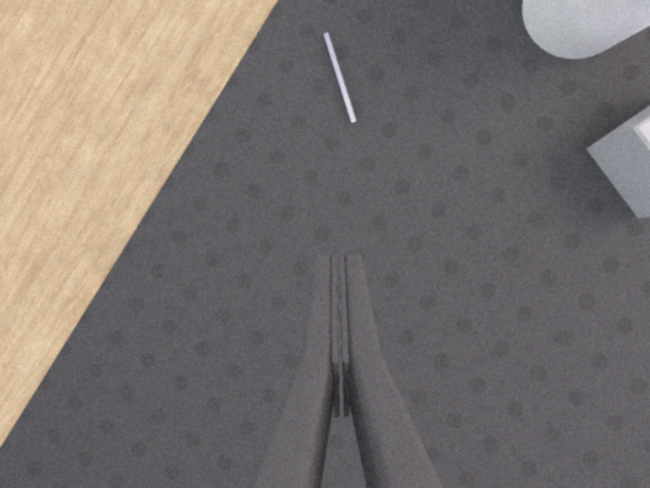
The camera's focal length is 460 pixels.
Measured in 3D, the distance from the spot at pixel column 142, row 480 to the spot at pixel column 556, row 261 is 27.8 cm.
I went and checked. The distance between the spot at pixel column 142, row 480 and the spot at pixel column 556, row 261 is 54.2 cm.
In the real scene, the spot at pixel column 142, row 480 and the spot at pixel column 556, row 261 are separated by 54.2 cm, point to point.
